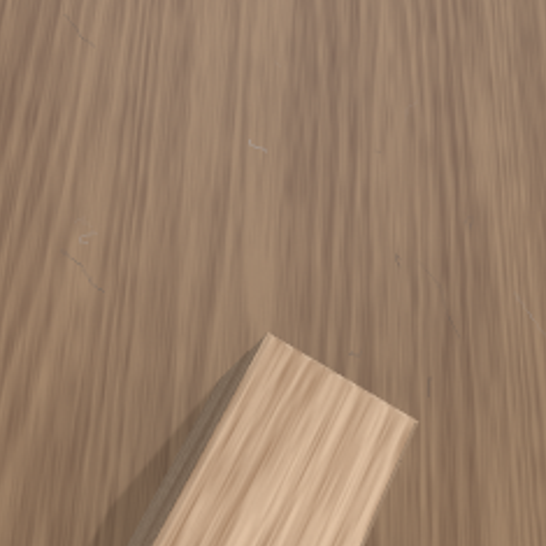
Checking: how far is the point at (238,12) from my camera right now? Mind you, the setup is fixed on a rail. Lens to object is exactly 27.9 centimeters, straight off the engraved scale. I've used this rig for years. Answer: That's 27.9 centimeters.
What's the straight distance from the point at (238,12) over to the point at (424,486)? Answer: Straight line: 16 centimeters.
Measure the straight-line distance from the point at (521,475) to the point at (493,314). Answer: I get 4.9 centimeters.
